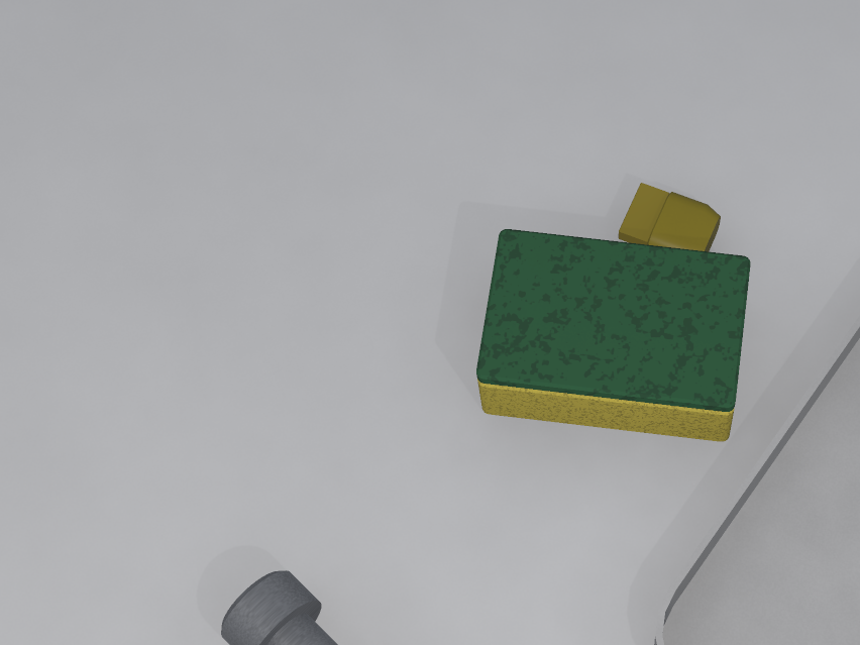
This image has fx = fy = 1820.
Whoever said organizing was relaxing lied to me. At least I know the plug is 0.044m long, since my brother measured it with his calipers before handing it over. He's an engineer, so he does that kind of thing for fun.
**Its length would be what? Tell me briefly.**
0.044m end to end.

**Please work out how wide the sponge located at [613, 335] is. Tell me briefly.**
0.115m

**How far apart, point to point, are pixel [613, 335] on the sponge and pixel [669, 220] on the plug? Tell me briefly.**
0.081m

